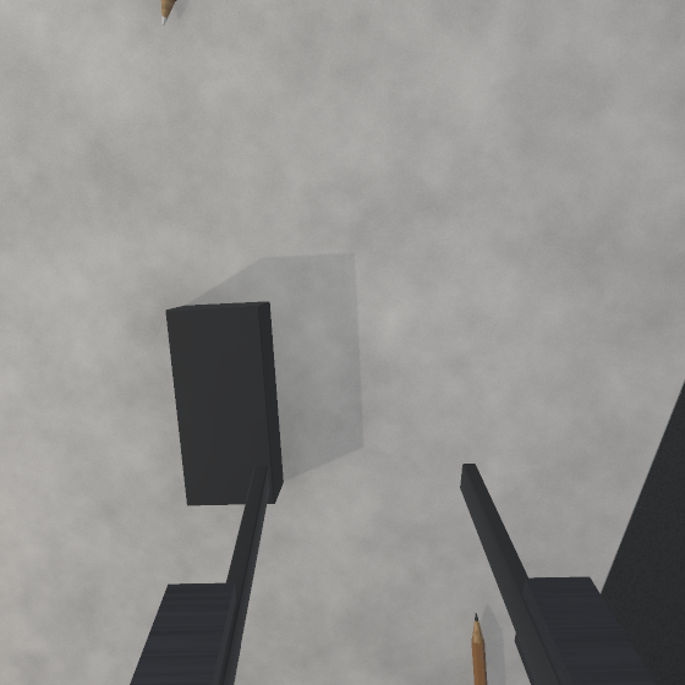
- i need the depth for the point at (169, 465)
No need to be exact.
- 33cm
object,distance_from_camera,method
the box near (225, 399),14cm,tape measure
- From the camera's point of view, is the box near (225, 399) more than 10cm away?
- yes
